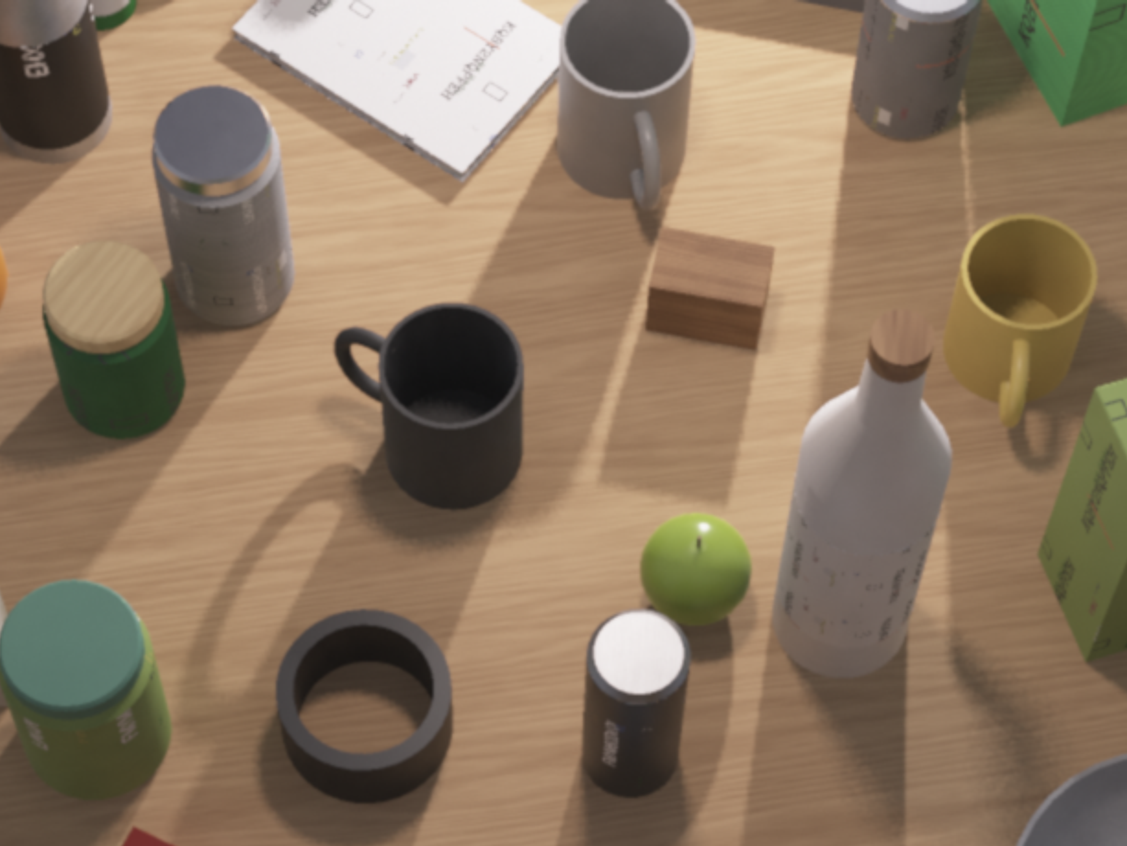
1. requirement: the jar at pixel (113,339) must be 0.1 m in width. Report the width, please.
0.07 m
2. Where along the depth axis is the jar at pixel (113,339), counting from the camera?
1.64 m
